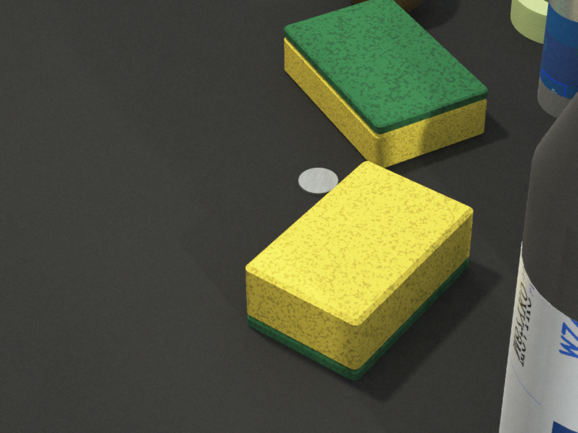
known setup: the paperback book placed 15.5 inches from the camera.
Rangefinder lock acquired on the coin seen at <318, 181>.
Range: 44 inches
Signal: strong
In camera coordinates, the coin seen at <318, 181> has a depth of 44 inches.
